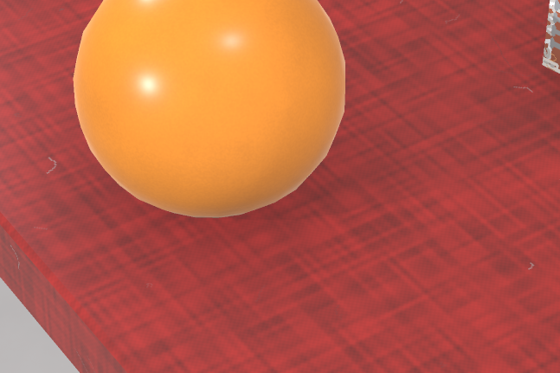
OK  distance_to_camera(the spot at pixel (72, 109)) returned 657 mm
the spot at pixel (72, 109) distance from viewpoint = 657 mm
